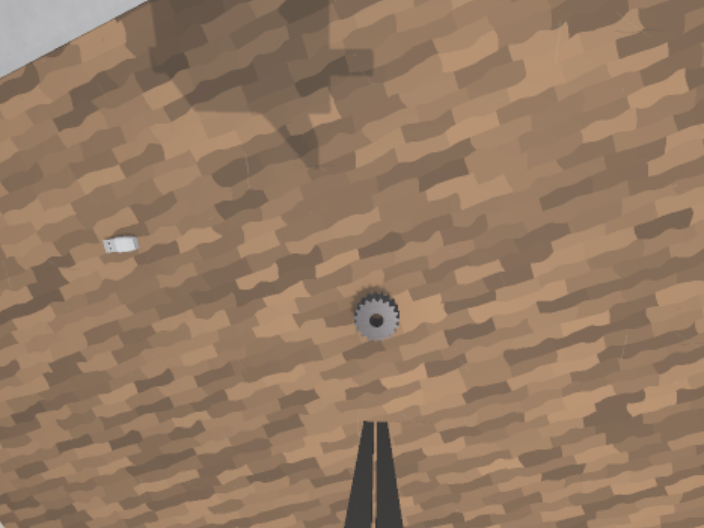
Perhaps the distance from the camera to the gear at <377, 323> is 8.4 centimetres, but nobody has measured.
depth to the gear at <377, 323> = 36.3 centimetres
